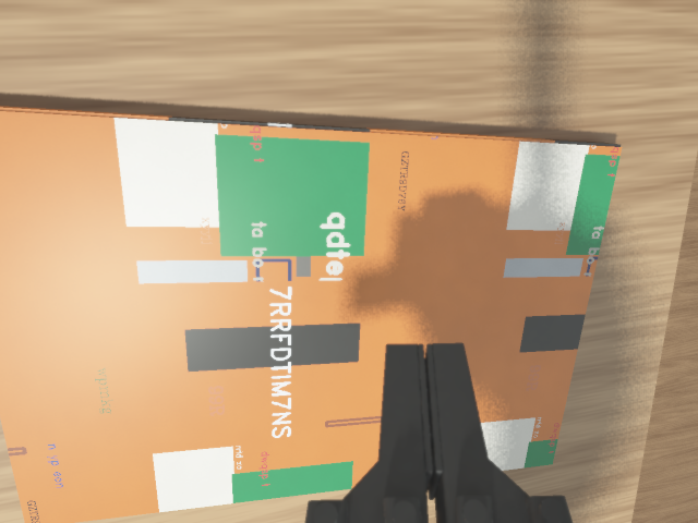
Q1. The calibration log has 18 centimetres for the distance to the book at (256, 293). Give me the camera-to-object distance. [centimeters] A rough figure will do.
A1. 18 centimetres

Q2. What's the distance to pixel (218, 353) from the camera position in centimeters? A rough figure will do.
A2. About 19 centimetres

